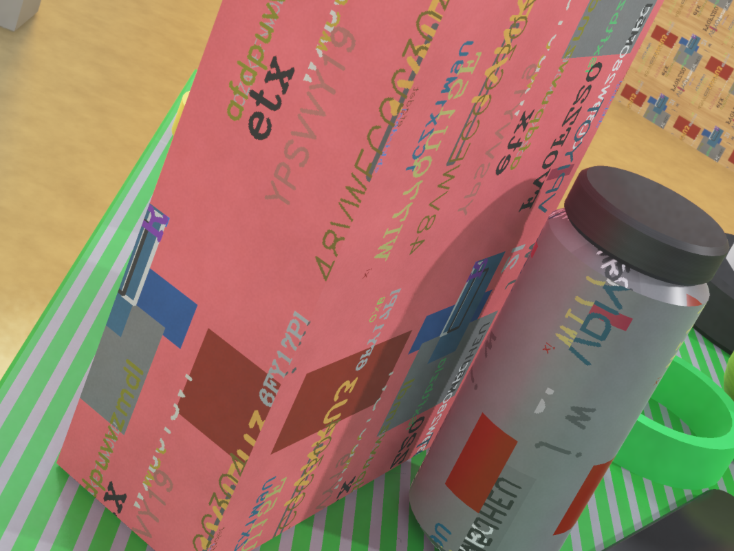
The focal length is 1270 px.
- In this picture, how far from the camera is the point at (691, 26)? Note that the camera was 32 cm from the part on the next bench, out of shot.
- About 376.7 cm.
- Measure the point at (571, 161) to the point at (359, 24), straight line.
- About 15.4 cm.
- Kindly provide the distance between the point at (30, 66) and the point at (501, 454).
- About 210.1 cm.
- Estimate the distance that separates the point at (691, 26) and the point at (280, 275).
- About 362.3 cm.
